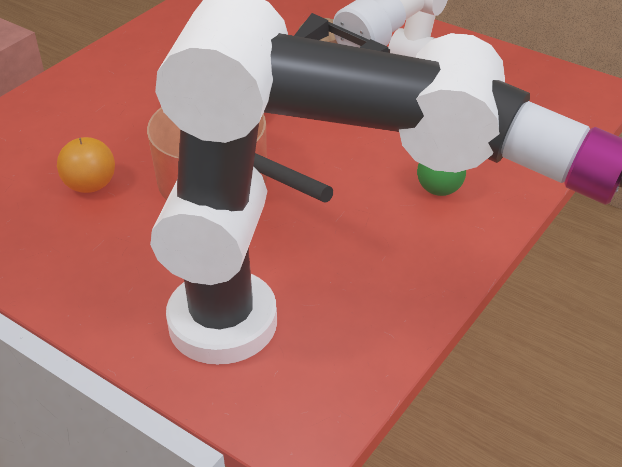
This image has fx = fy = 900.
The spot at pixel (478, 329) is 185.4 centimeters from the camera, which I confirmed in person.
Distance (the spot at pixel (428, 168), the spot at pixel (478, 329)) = 80.7 centimeters.
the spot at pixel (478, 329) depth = 185.4 centimeters.
